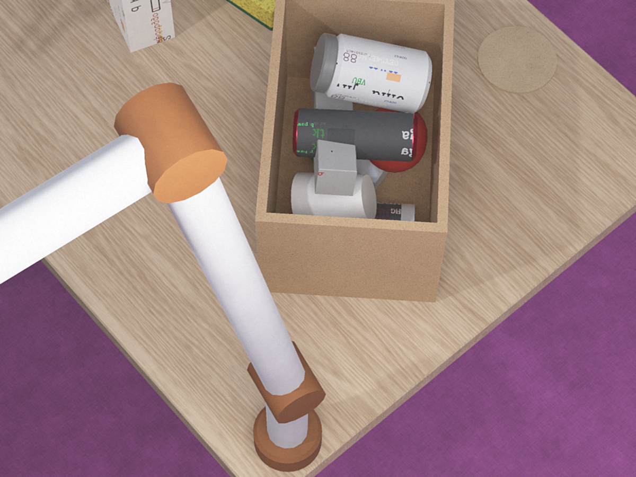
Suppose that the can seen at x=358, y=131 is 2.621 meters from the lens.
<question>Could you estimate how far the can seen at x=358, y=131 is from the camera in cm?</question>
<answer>262.1 cm</answer>
